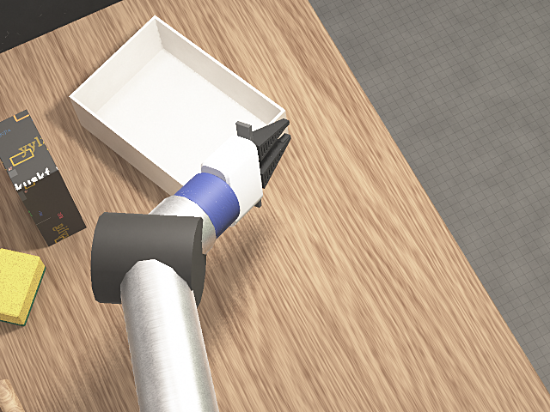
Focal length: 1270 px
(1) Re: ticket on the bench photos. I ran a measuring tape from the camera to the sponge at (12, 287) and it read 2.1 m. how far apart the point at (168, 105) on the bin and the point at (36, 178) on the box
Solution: 0.37 m
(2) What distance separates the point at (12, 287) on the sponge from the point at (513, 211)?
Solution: 1.54 m
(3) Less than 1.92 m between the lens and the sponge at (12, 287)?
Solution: no
